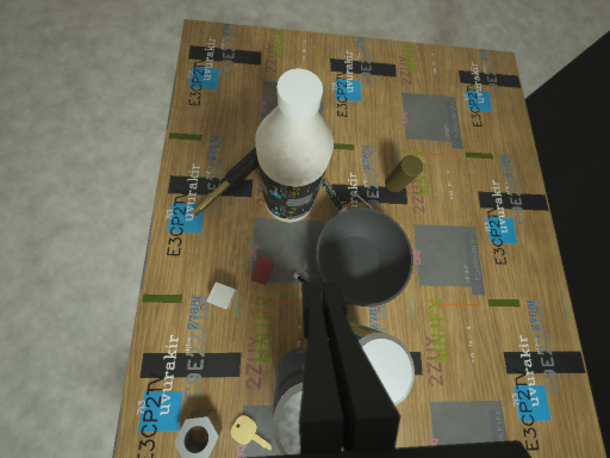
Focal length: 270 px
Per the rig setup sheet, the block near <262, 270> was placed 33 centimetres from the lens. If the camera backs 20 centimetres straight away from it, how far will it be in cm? 53 centimetres
